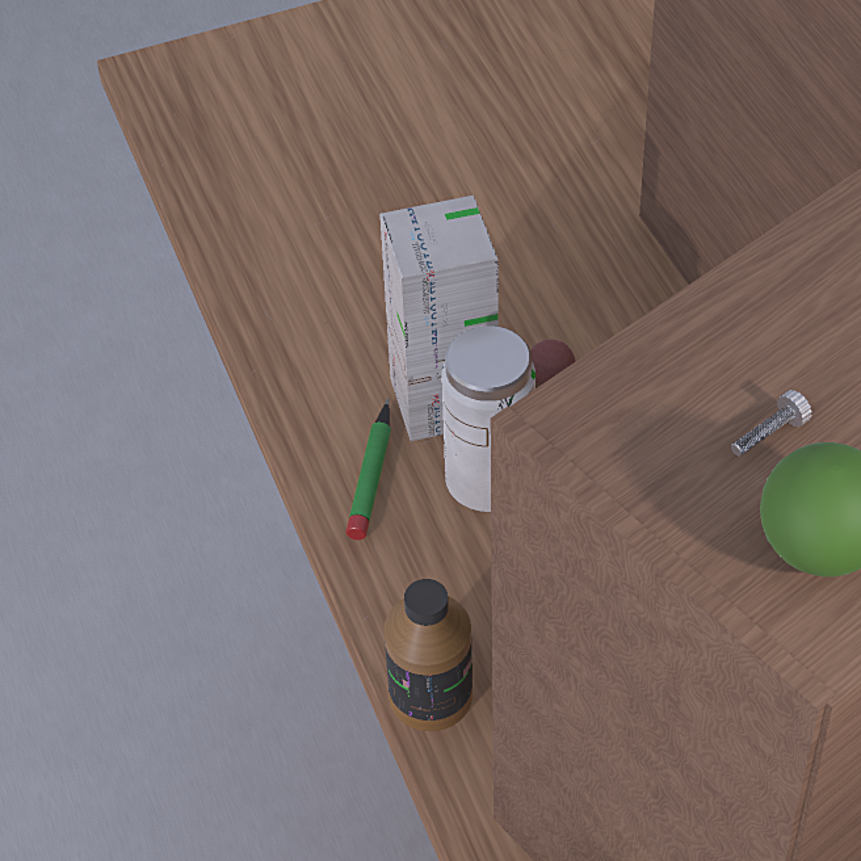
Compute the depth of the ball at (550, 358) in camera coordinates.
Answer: 1.68 m
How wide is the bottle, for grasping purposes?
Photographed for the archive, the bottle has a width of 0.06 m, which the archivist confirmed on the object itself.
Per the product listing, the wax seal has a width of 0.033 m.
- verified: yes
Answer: 0.06 m
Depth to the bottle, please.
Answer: 1.45 m
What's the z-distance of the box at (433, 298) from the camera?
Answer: 1.58 m
